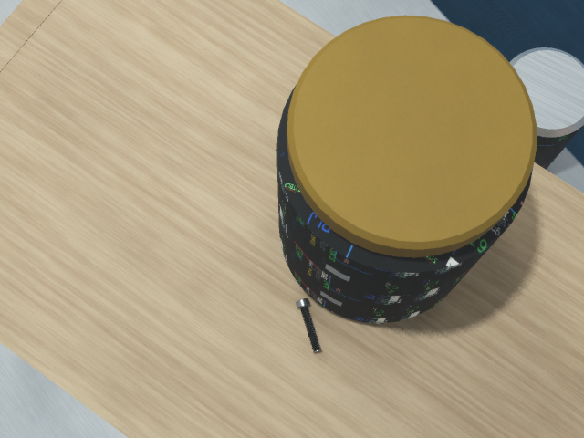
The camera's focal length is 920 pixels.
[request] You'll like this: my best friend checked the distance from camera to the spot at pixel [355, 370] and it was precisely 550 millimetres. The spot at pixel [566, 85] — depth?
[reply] approximately 841 millimetres
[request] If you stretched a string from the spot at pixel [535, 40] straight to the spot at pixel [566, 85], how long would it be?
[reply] approximately 1036 millimetres
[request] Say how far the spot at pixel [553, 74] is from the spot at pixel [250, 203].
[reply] approximately 397 millimetres
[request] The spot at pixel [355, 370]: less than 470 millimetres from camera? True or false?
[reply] false
